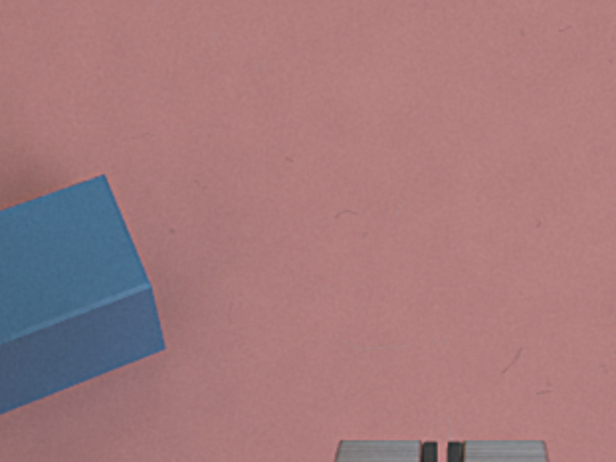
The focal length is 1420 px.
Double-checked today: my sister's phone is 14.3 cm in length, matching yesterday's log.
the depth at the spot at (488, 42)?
It's about 25.5 cm away.
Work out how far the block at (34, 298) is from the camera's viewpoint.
20.6 cm, roughly.
